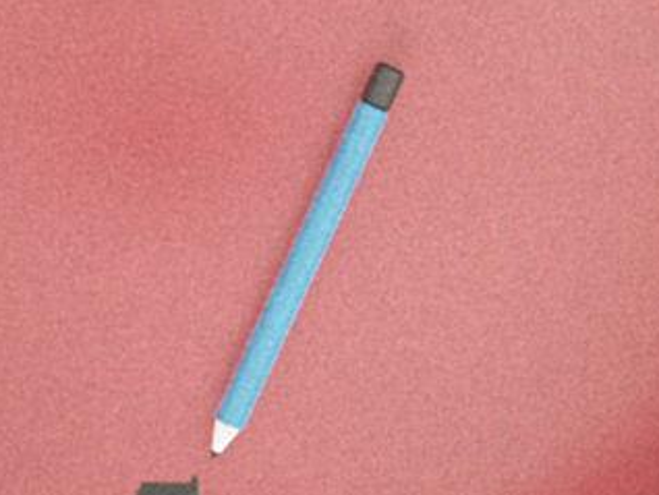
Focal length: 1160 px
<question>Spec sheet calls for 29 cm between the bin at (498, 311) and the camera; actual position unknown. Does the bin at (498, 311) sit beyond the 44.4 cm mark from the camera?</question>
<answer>no</answer>
